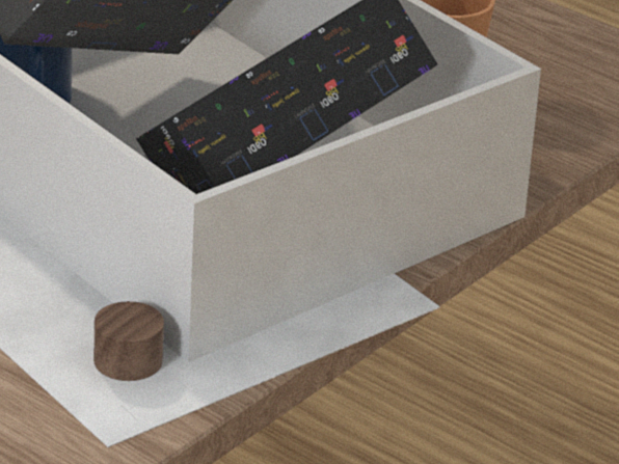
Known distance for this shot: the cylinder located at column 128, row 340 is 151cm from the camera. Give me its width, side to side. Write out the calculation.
Depth ≈ 151.0 cm (given)
Edge pixels: (93, 340), (162, 340)
Size in the image = 162 − 93 = 69 px
Focal length ≈ 2460 px
True size = depth × size in the image / focal length = 151.0 × 69 / 2460 = 4.2 cm
